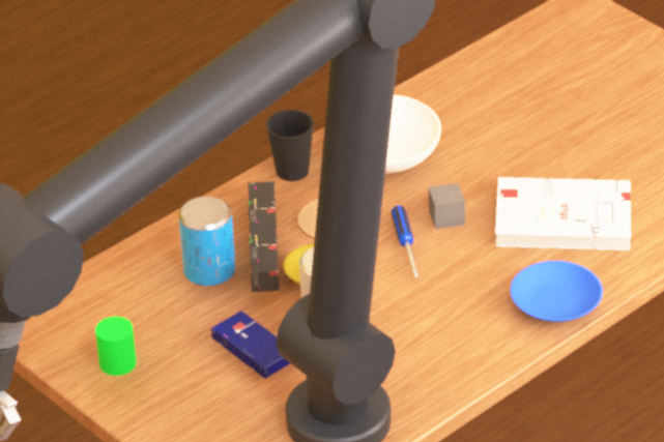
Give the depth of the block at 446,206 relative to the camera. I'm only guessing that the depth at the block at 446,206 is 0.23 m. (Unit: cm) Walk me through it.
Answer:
Actual span ≈ 5.1 cm
Endpoints: (429, 208), (464, 203)
Apparent span = √((464 - 429)² + (208 - 203)²) = 35 px
Focal length ≈ 2610 px
Distance from the camera = focal length · actual span / apparent span = 2610 · 5.1 / 35 = 380.3 cm
